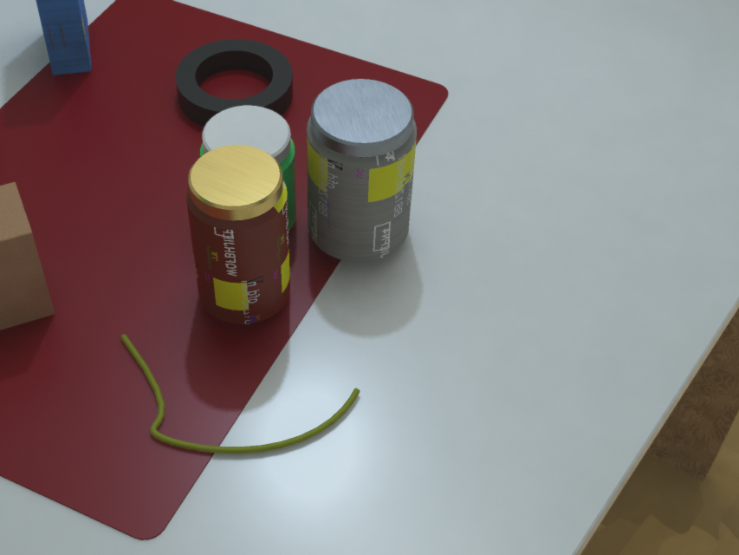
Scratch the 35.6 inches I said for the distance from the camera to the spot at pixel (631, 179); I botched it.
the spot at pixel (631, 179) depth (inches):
41.3
